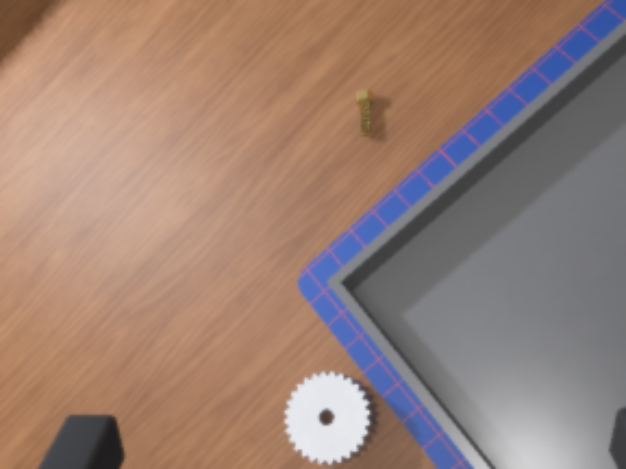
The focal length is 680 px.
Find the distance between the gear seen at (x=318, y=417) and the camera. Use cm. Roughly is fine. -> Approximately 34 centimetres.
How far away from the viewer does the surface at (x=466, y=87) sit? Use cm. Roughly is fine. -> Maybe 38 centimetres.
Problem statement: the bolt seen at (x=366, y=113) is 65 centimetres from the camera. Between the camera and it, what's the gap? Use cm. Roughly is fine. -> 65 centimetres.
